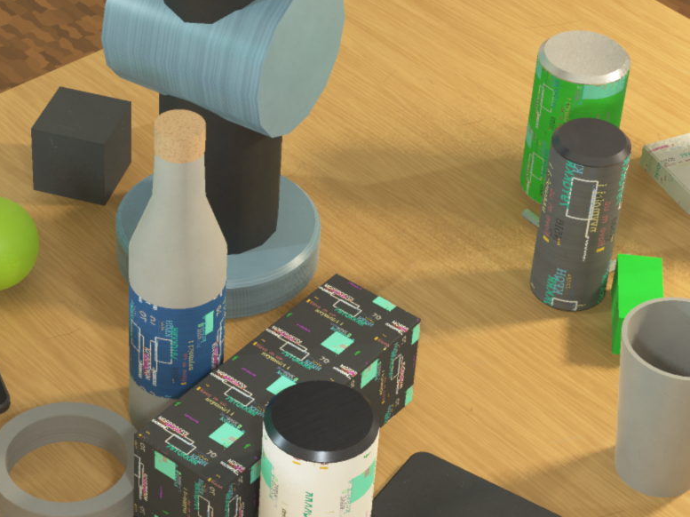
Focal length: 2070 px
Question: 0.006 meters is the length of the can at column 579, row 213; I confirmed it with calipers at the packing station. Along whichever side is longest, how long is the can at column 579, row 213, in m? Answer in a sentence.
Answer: About 0.14 meters, going by the photo. Is 0.006 meters a typo?

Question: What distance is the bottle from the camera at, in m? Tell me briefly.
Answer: Maybe 1.24 meters.

